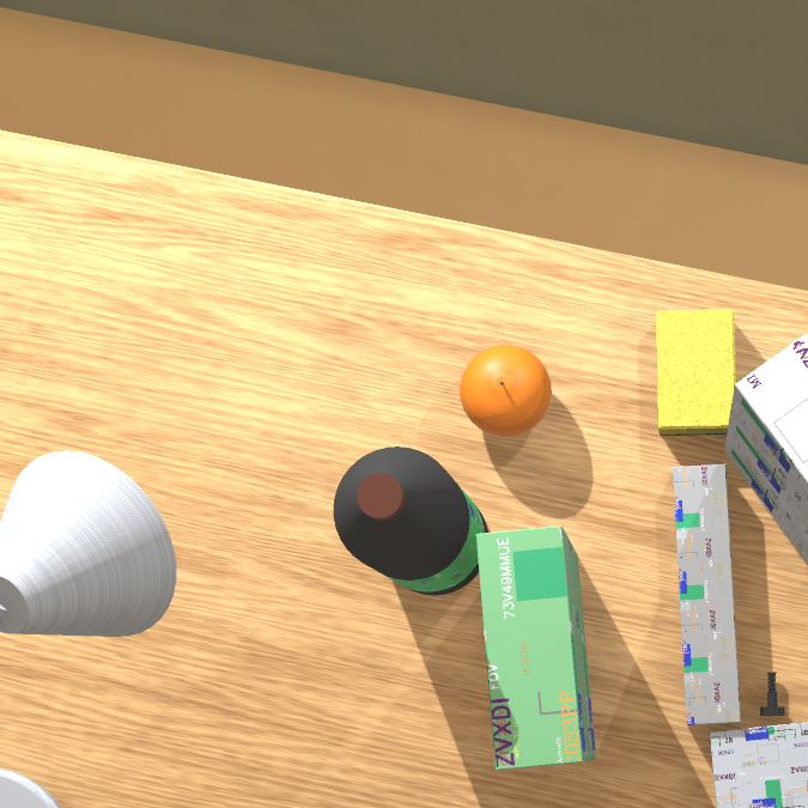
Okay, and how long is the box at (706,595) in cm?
20
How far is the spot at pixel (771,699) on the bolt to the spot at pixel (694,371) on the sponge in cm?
27
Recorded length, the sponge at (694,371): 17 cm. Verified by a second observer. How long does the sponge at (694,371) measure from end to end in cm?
17
